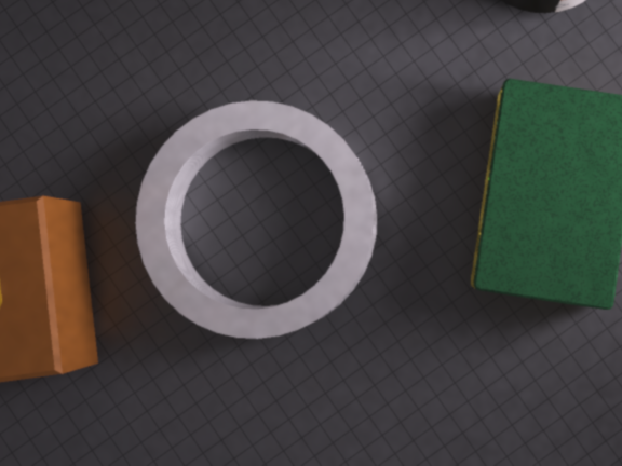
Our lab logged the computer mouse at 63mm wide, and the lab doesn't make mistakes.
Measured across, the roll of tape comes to 100mm.
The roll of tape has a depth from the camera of 382mm.
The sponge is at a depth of 369mm.
